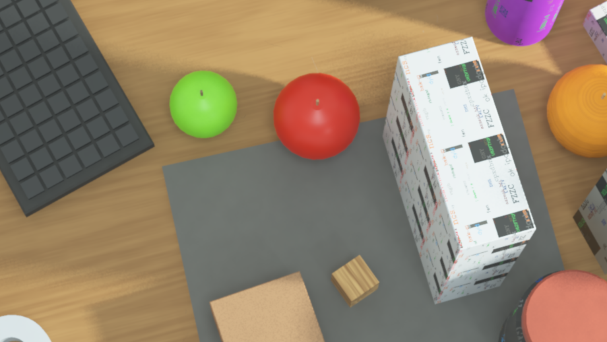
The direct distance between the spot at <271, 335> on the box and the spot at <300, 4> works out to 0.32 m.
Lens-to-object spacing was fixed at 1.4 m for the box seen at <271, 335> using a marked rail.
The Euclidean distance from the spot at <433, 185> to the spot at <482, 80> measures 0.09 m.
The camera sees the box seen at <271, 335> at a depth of 1.4 m.
